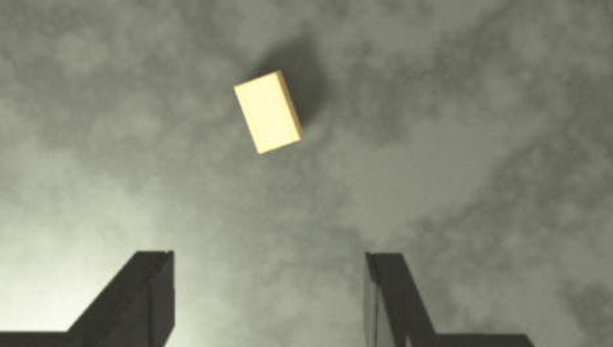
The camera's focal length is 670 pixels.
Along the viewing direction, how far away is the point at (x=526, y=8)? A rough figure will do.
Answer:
35 cm.
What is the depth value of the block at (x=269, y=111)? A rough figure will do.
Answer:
34 cm.
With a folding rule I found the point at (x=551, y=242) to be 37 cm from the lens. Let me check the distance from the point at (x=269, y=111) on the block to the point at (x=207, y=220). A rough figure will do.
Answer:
8 cm.
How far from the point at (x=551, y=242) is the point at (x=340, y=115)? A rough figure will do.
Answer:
14 cm.
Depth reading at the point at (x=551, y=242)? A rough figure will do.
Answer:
37 cm.
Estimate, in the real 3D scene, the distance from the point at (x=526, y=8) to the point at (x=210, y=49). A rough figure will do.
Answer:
17 cm.
